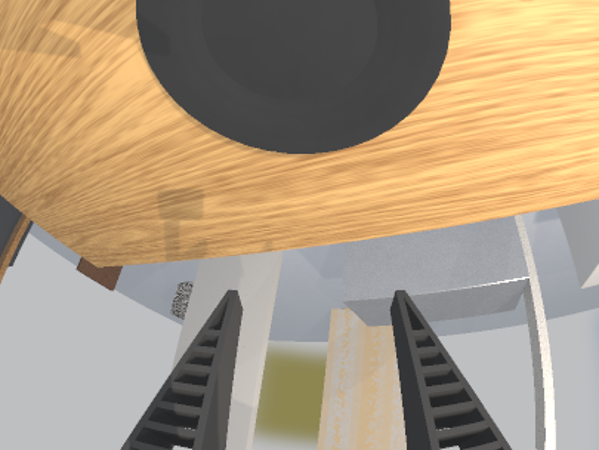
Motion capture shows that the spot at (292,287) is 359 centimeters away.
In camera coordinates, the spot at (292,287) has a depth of 359 centimeters.
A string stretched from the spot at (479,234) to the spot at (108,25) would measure 171.1 centimeters.
